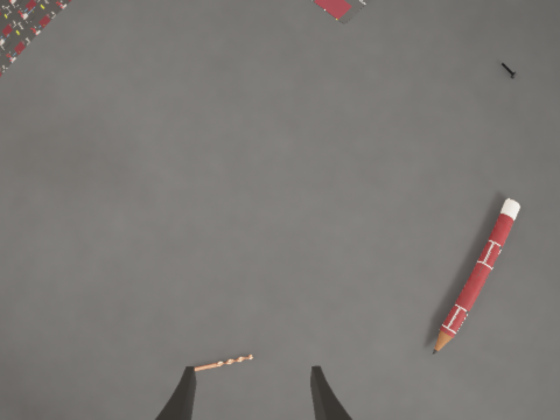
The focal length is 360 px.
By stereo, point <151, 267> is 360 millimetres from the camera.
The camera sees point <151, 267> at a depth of 360 millimetres.
